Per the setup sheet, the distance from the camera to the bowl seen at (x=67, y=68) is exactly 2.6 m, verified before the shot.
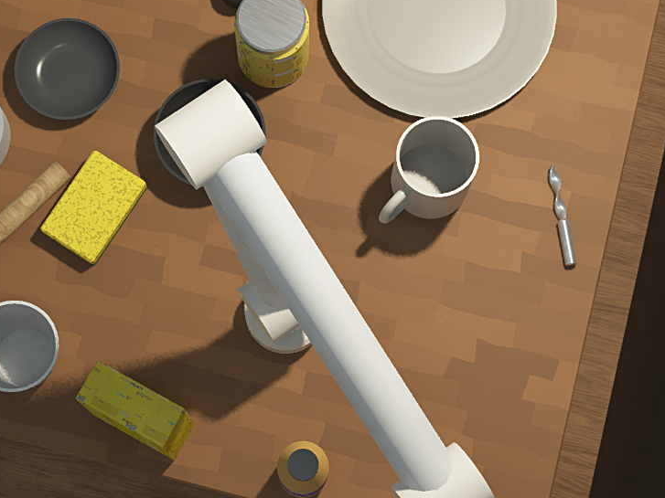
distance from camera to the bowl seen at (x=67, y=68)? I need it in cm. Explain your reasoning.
Distance from the camera ≈ 260.0 cm (given)
So the depth is 260.0 cm.
